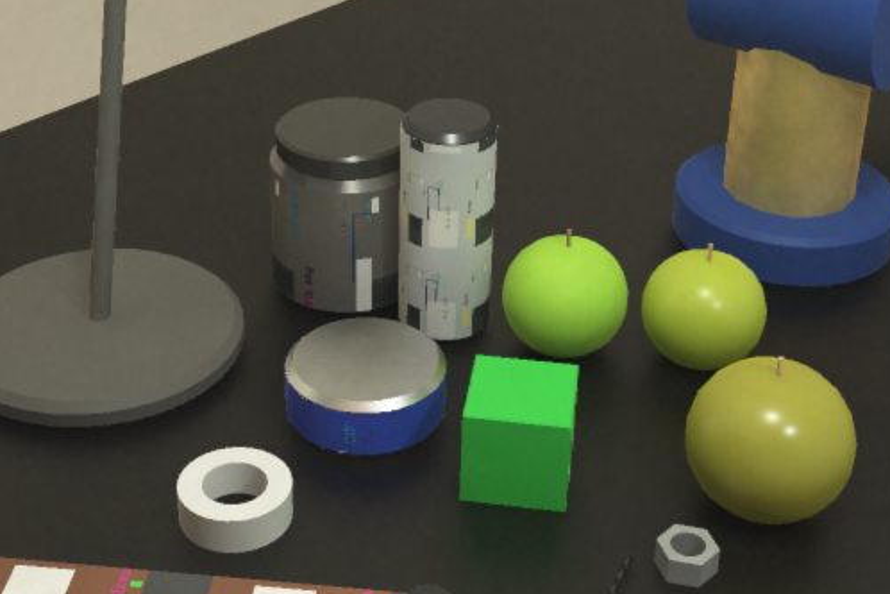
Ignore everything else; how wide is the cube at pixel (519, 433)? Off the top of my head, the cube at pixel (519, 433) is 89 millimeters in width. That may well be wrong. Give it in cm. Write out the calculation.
Depth ≈ 77.6 cm
Endpoints: (463, 427), (572, 438)
Size in pixels = √((572 − 463)² + (438 − 427)²) = 110 px
Focal length ≈ 1610 px
Real size = depth × size in pixels ÷ focal length = 77.6 × 110 ÷ 1610 = 5.3 cm
